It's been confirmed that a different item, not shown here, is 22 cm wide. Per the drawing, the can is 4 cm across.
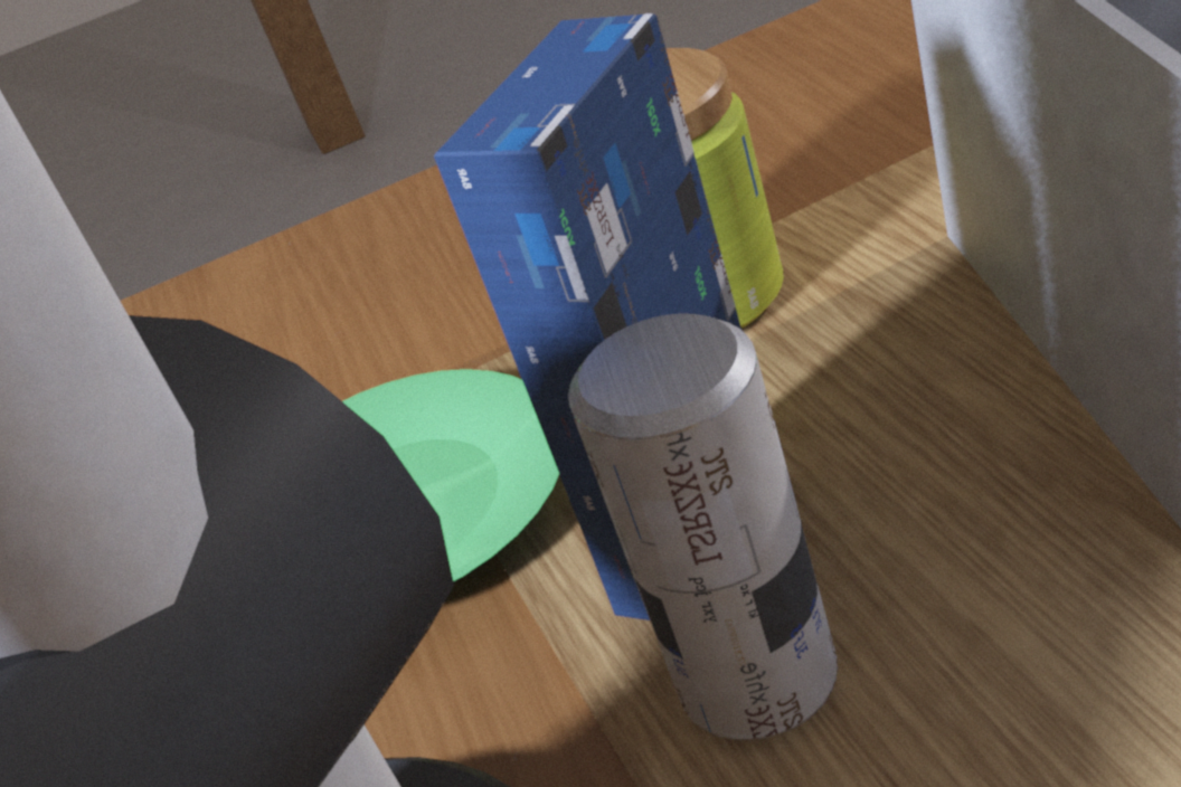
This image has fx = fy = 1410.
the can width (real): 4 cm
